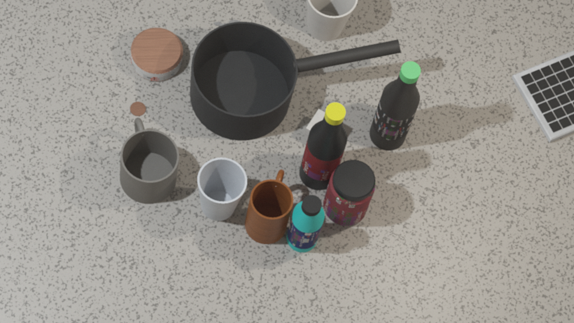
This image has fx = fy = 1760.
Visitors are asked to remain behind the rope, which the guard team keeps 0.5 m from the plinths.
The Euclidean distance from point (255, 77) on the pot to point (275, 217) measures 0.3 m.
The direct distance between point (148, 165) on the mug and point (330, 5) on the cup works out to 0.4 m.
